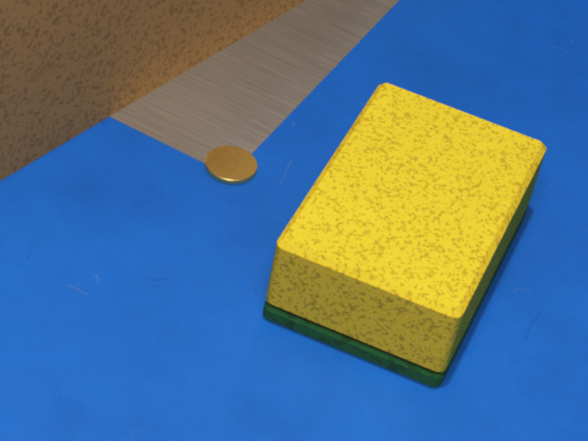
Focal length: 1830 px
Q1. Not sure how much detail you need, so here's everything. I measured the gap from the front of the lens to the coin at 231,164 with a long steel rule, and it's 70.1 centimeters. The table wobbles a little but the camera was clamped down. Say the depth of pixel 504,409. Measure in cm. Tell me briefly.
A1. 63.3 cm.

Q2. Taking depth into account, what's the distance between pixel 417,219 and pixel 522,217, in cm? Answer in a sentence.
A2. It comes to 7.3 cm.

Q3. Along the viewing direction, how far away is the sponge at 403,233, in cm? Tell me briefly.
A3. 63.4 cm from the camera.

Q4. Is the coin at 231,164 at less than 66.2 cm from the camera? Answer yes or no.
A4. No.

